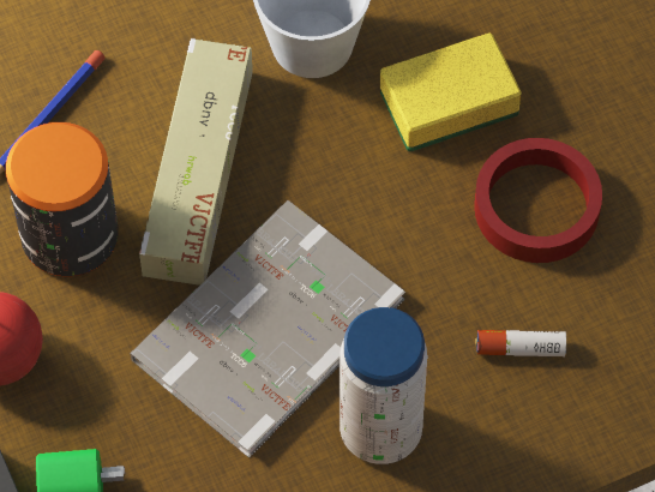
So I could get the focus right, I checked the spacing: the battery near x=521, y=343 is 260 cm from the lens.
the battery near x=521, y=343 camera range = 260 cm.
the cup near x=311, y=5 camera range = 280 cm.
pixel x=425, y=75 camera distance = 272 cm.
